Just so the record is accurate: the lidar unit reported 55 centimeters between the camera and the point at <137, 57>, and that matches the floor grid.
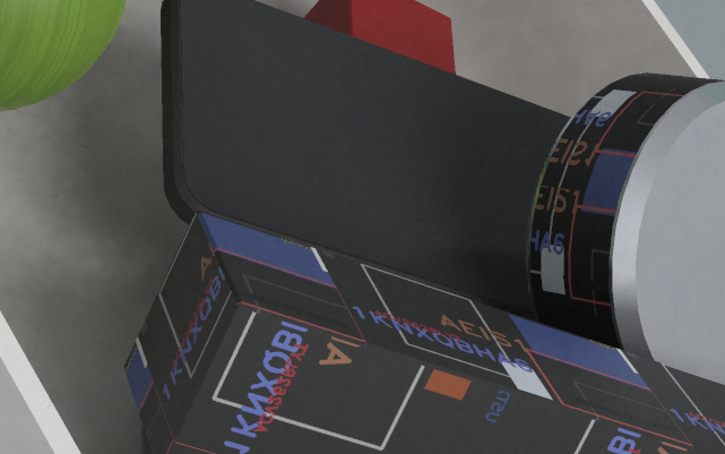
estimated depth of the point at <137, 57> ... 55 centimeters
